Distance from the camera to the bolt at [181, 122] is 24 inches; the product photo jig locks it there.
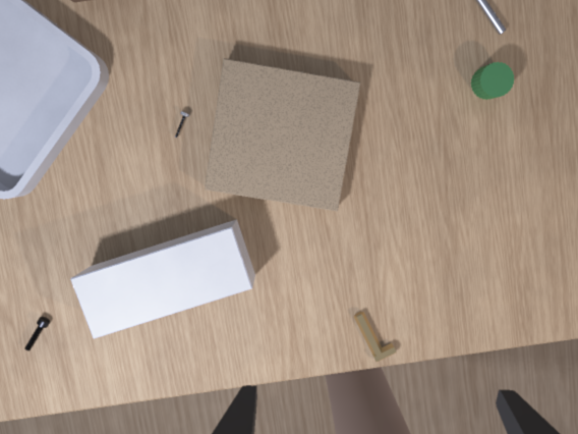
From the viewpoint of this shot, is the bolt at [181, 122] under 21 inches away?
No.
